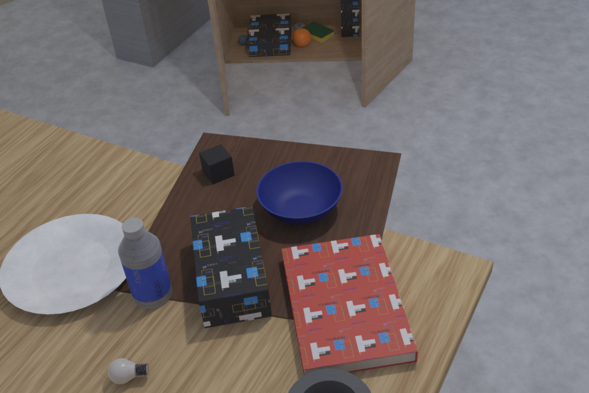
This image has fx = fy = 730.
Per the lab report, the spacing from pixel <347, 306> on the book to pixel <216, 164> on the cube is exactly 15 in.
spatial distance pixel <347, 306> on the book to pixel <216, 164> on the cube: 15 in
